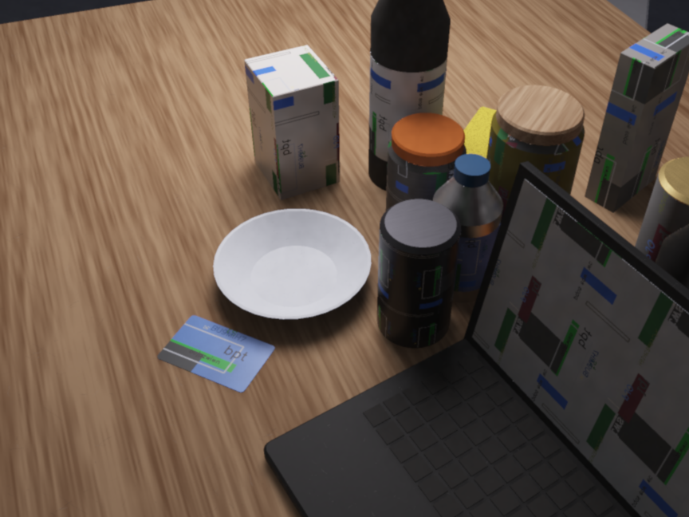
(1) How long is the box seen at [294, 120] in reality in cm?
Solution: 14.7 centimetres.
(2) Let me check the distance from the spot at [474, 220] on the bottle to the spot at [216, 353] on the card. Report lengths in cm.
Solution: 24.9 centimetres.
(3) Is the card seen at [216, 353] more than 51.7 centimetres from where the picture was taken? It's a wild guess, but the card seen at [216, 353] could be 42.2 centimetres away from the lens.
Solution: Yes.
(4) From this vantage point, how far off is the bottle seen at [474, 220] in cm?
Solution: 68.7 centimetres.
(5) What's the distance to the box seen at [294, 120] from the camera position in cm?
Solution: 79.2 centimetres.
